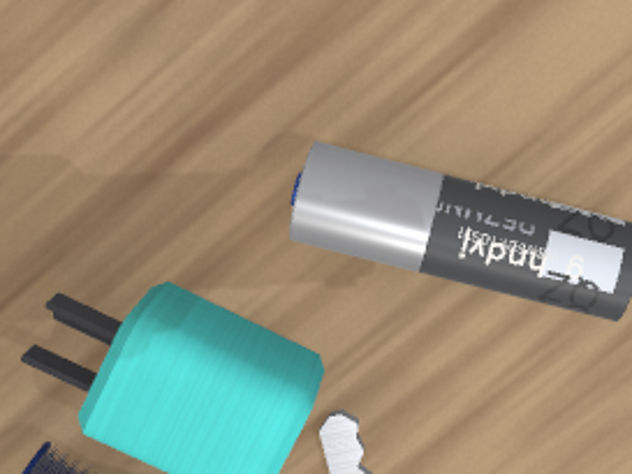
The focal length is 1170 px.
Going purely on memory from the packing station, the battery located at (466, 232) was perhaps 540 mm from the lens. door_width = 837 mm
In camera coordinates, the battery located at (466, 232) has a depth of 230 mm.
